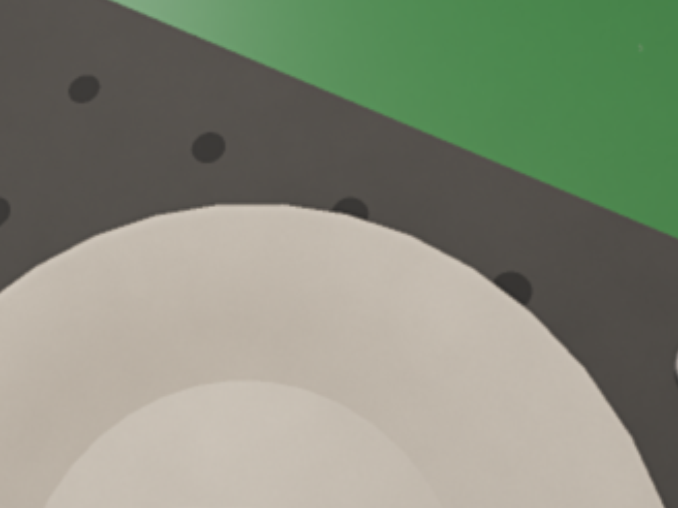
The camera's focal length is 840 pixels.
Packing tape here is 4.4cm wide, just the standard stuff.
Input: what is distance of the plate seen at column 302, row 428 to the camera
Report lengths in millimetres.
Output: 199 mm
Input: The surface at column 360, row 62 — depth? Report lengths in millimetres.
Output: 239 mm
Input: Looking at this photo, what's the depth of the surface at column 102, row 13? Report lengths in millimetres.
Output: 255 mm
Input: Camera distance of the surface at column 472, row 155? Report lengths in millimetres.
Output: 225 mm
